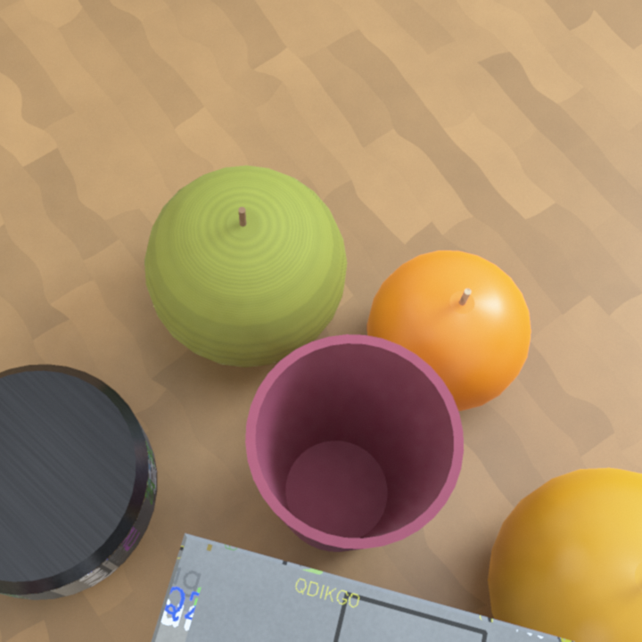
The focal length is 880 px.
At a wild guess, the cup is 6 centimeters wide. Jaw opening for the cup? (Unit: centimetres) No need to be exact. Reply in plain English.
7 centimeters wide.
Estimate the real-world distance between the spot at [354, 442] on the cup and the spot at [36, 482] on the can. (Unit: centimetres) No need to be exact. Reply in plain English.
Looks like 12 centimeters.
